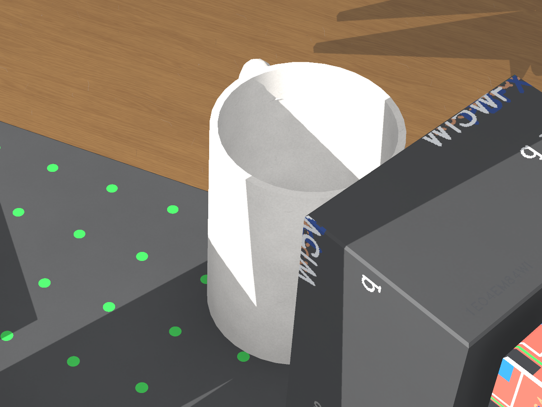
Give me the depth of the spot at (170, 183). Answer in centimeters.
I'd estimate 59.1 cm.

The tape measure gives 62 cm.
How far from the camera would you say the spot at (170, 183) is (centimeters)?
62 cm from the camera.

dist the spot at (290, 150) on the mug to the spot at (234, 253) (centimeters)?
I get 6.8 cm.

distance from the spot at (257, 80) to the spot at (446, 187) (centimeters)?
15.2 cm

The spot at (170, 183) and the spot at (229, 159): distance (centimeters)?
Straight line: 14.2 cm.

